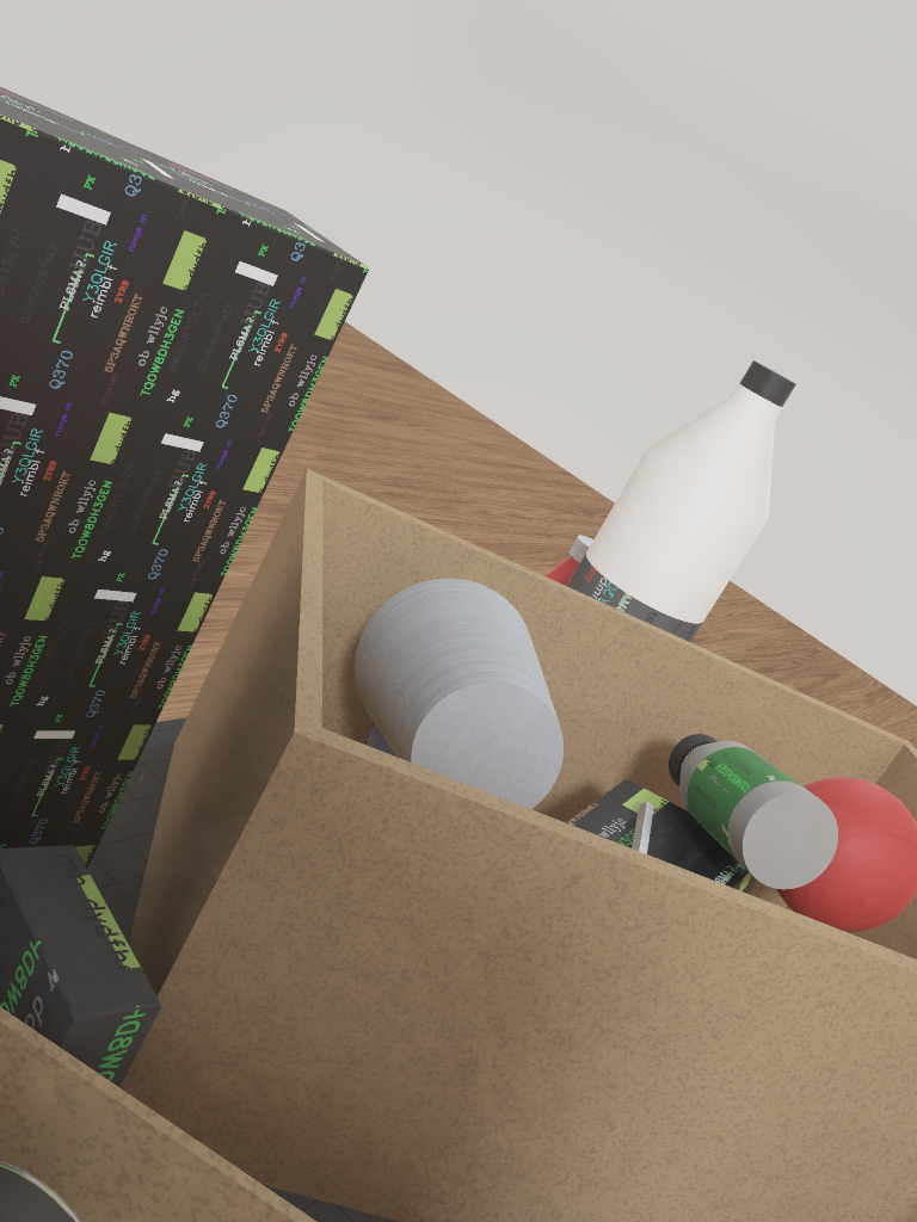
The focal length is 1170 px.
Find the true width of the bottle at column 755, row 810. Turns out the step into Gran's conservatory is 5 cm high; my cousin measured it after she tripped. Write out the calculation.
Distance ≈ 50.4 cm
Edge pixels: (718, 841), (782, 773)
Size in pixels = sqrt((782 - 718)^2 + (841 - 773)^2) = 93 px
Actual size = distance * size in pixels / focal length = 50.4 * 93 / 1170 = 4.0 cm
